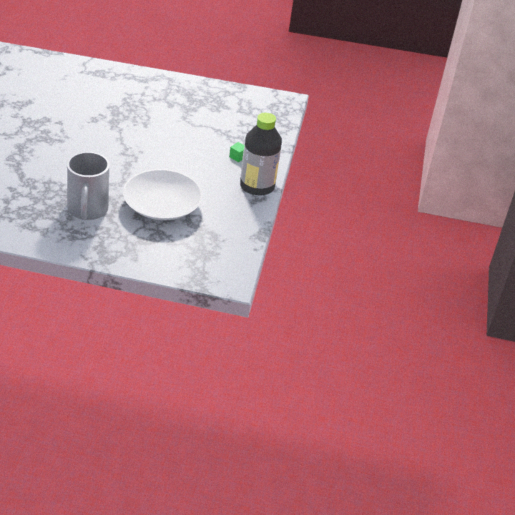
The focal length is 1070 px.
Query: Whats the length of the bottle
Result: 0.5 feet
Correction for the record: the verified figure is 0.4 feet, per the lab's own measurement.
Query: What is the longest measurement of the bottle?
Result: 0.4 feet
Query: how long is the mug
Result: 0.3 feet
